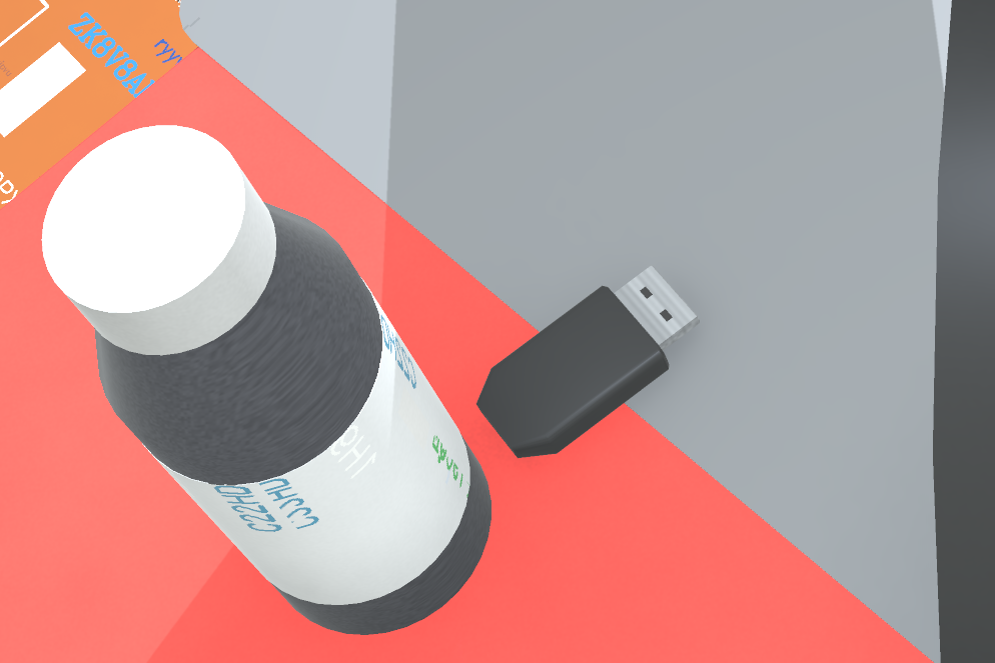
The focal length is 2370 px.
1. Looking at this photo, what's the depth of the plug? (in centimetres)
42 cm
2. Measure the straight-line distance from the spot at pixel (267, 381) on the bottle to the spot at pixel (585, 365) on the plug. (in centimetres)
9.2 cm
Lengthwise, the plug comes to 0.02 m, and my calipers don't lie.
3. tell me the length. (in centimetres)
2 cm
